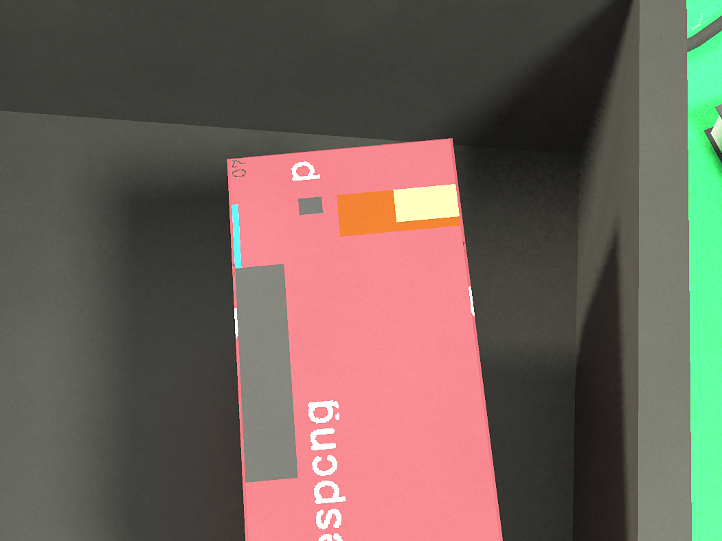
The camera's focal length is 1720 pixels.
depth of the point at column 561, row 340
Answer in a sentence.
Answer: The camera is 58.7 cm from the point at column 561, row 340.
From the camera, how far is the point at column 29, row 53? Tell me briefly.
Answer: Around 57.4 cm.
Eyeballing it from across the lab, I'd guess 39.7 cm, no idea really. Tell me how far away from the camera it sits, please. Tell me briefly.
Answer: Roughly 57.4 cm.
